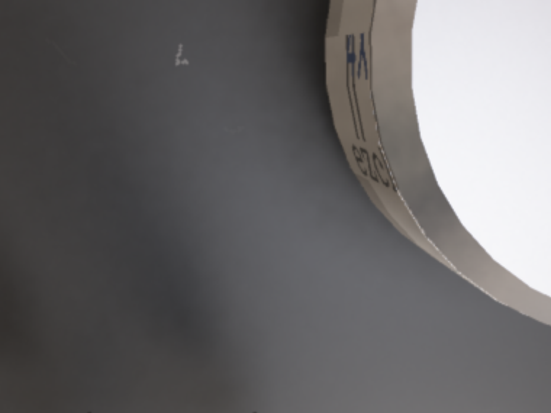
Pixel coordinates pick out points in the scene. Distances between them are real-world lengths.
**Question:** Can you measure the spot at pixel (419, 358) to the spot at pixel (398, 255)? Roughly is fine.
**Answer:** 2 centimetres

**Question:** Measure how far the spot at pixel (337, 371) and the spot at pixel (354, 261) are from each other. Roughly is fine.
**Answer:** 2 centimetres

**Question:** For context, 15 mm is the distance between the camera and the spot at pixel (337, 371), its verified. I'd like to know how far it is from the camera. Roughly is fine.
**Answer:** I think there's been a mix-up: it looks like 15 centimetres, not 15 mm.

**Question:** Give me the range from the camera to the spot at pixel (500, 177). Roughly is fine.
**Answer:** 11 centimetres

